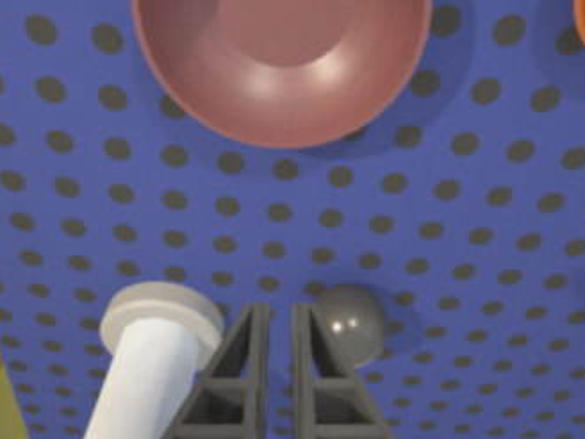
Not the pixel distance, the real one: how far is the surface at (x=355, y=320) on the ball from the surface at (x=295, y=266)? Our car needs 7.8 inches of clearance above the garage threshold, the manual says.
2.3 inches.

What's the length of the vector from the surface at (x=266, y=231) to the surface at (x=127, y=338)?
5 inches.

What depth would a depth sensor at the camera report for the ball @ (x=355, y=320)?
12.7 inches.

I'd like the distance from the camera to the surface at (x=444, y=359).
16.5 inches.

